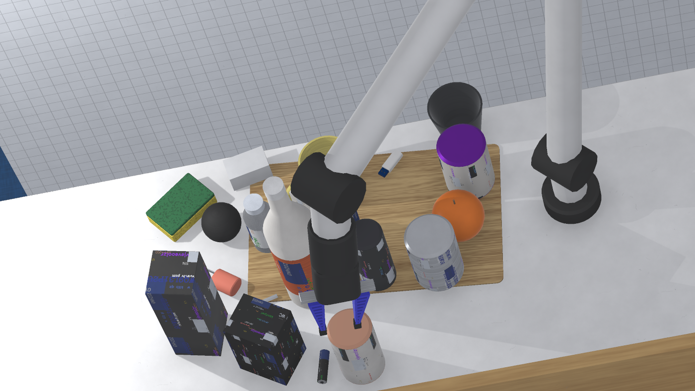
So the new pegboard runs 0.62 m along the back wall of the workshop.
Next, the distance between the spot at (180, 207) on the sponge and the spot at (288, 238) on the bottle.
0.32 m
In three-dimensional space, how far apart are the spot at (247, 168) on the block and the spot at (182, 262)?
0.3 m
